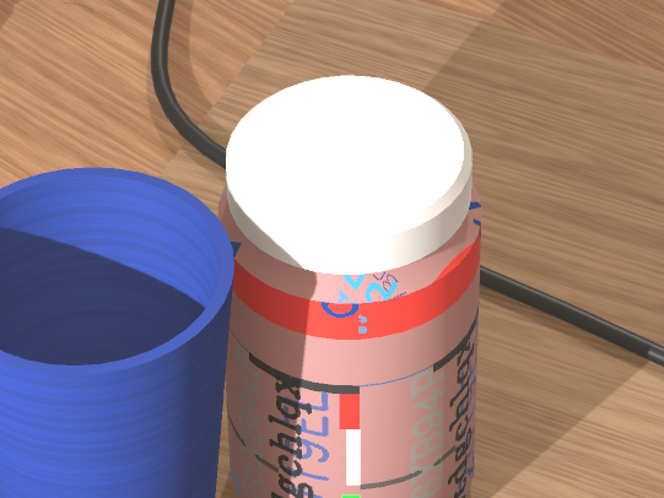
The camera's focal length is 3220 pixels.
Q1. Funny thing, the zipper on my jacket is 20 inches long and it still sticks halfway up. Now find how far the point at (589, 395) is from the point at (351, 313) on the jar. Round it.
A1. 5 inches

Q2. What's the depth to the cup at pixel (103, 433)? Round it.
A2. 29 inches

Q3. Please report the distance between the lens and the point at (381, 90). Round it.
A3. 31 inches

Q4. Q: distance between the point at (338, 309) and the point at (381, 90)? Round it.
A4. 2 inches

